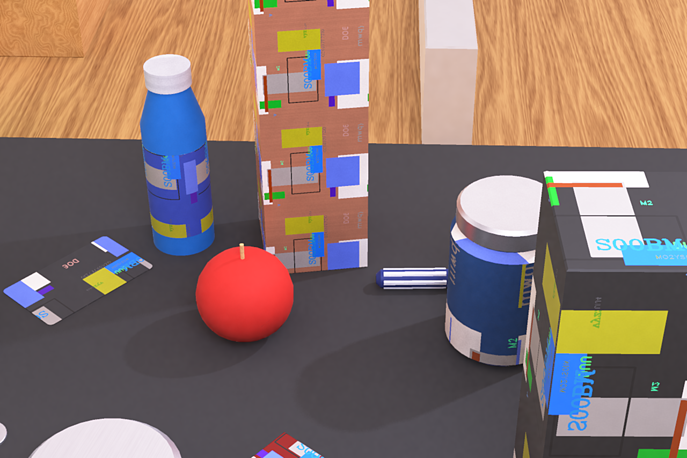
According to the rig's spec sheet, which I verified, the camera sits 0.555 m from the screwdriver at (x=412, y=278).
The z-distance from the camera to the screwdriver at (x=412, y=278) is 0.555 m.
